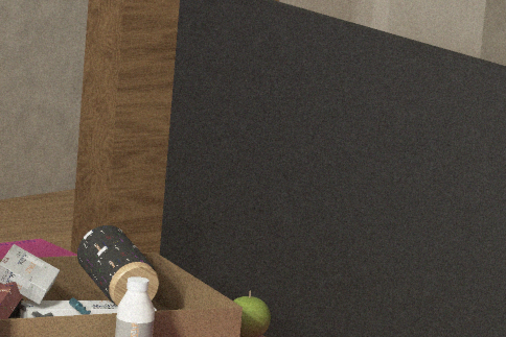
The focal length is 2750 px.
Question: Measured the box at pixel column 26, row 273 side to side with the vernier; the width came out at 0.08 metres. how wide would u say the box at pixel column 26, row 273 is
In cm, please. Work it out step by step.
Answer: Real span = 8.0 cm (your figure)
No estimate is needed, so the answer is 8.0 cm.
